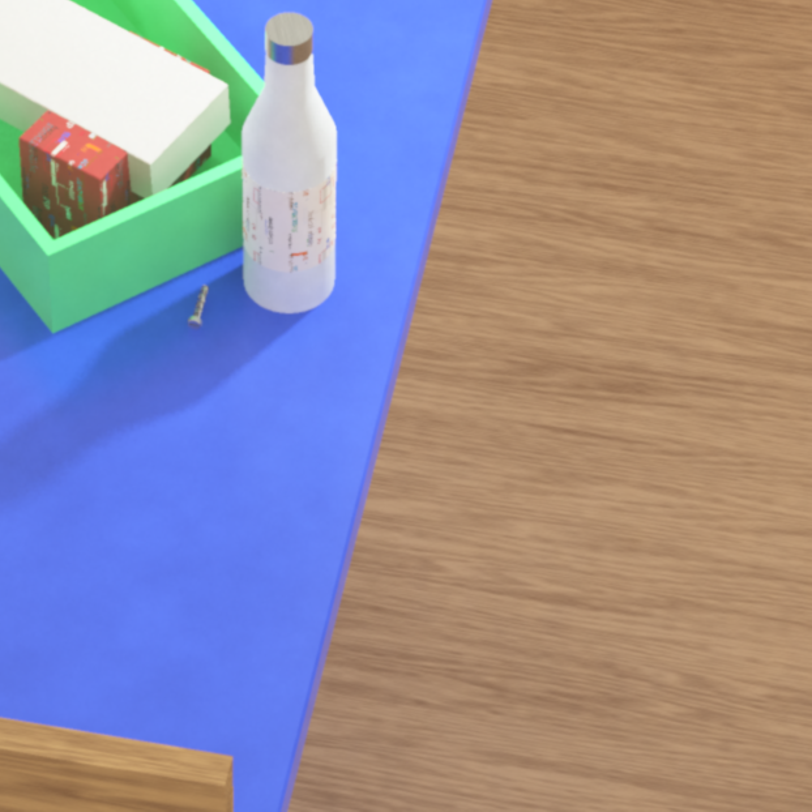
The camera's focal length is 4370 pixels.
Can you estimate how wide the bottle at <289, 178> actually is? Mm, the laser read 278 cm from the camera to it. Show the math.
Depth: about 278.0 cm (as stated)
Opposite edges: (243, 162), (334, 162)
Apparent span = 334 - 243 = 91 px
Physical span = depth * apparent span / focal length = 278.0 * 91 / 4370 = 5.8 cm
